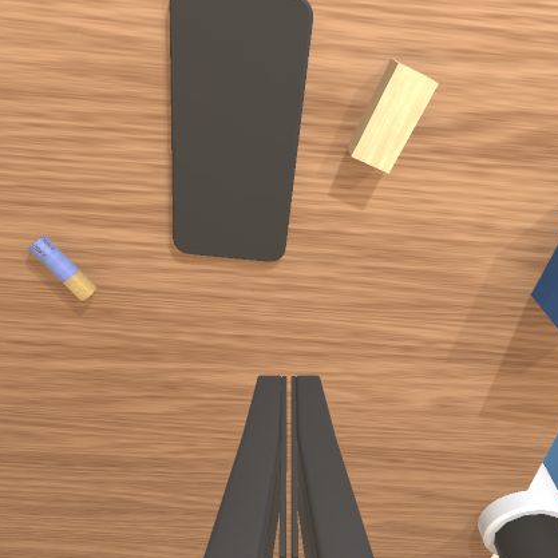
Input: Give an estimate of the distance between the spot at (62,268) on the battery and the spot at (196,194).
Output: ~4.3 inches
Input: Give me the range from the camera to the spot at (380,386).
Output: The depth is 16.4 inches.
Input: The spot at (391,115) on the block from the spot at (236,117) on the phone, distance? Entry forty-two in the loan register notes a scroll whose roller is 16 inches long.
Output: Somewhere around 3.6 inches.
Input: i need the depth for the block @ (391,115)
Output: 11.4 inches.
